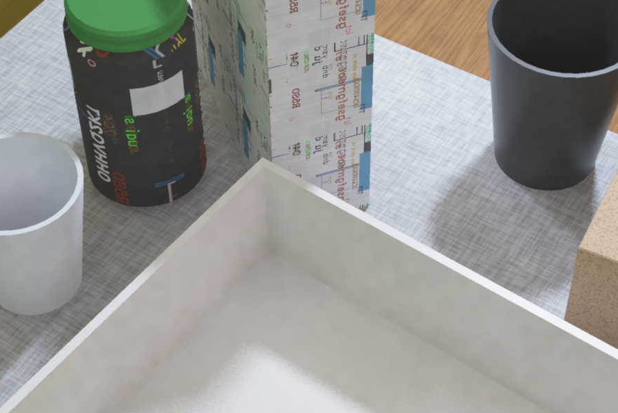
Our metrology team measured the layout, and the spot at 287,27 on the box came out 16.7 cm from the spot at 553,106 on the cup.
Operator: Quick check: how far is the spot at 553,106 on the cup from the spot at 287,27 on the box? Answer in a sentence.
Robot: The 3D distance between the spot at 553,106 on the cup and the spot at 287,27 on the box comes to 16.7 cm.
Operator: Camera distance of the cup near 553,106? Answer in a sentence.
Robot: Measured from the camera, the cup near 553,106 is 80.5 cm away.
